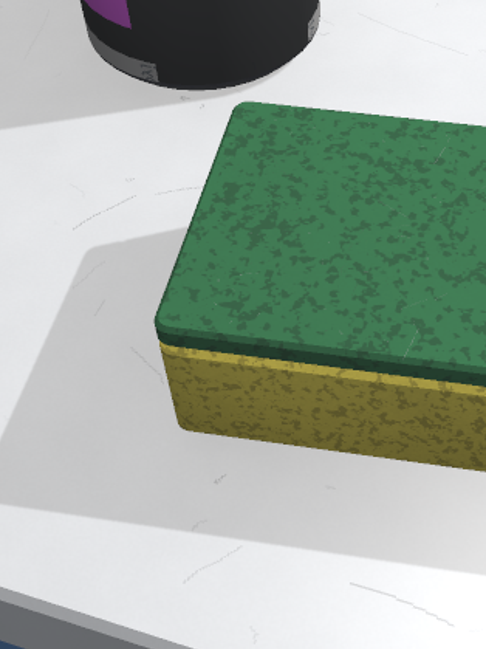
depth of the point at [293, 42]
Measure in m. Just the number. 0.314
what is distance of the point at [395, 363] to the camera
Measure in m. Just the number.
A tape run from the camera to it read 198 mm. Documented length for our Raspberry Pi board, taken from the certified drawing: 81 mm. 0.198
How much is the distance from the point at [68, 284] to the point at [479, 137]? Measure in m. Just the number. 0.109
